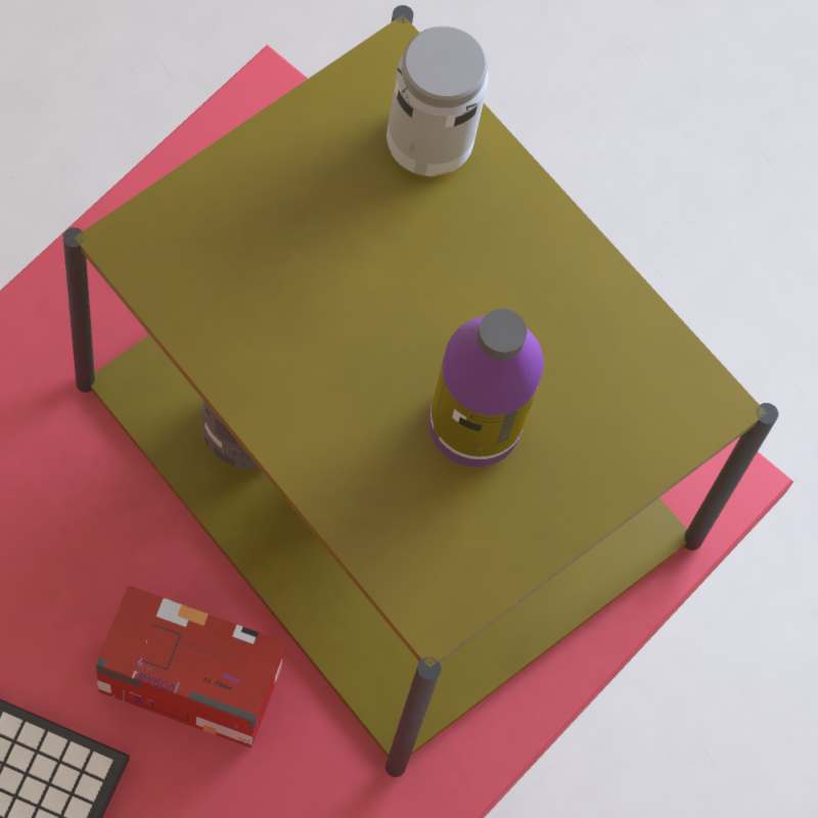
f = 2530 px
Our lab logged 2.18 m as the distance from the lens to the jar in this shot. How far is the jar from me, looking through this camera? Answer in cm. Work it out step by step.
Distance from the camera = 218.0 cm (as stated)
There's nothing to calculate: the depth is 218.0 cm.
